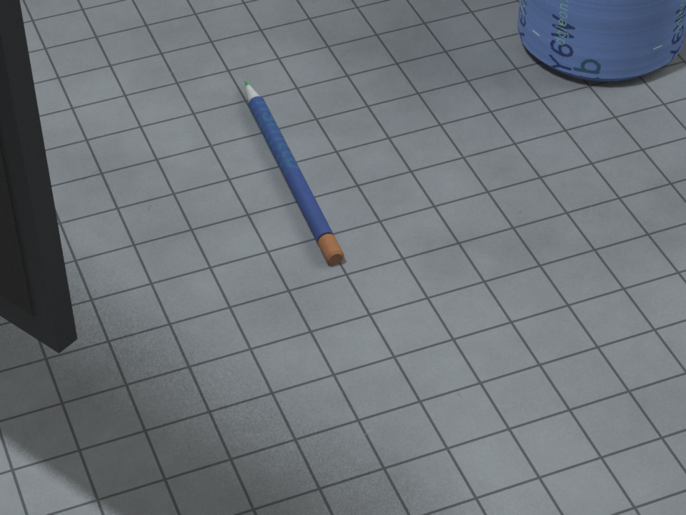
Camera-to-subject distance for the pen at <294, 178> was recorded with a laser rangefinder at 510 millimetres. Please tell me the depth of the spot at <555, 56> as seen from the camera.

548 millimetres

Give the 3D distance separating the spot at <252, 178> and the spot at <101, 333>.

78 millimetres

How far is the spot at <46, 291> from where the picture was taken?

370 millimetres

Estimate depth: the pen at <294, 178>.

510 millimetres

